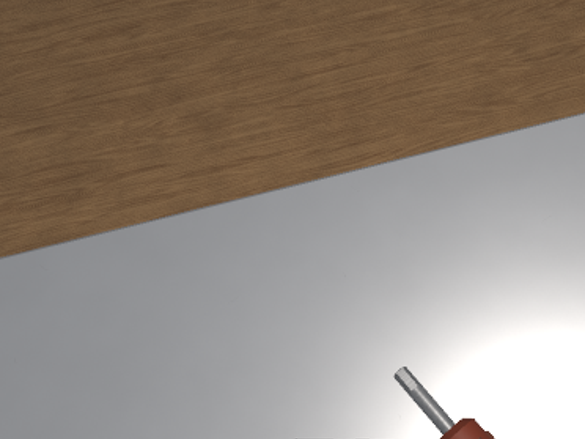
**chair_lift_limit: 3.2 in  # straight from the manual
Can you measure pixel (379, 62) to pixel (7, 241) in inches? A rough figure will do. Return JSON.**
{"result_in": 30}

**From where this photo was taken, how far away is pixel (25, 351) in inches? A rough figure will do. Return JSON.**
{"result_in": 12}

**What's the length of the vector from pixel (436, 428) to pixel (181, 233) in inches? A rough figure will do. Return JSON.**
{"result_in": 6}

